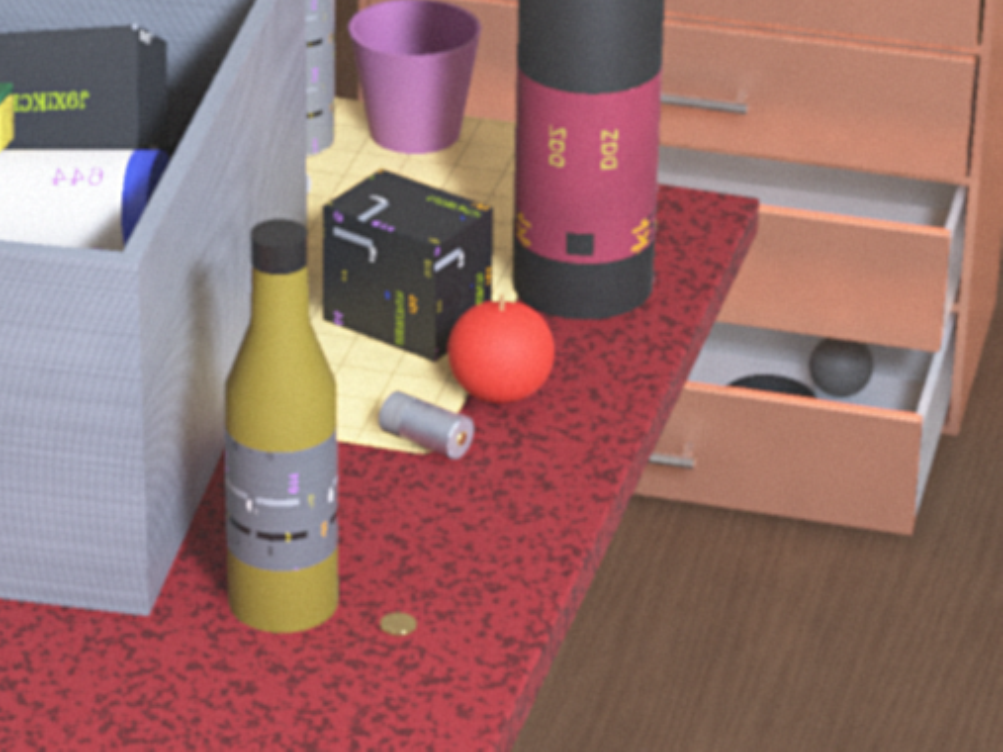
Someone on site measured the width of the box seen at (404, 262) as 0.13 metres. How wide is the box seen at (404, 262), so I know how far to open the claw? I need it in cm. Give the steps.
True span = 13.0 cm, as given
Answer: 13.0 cm
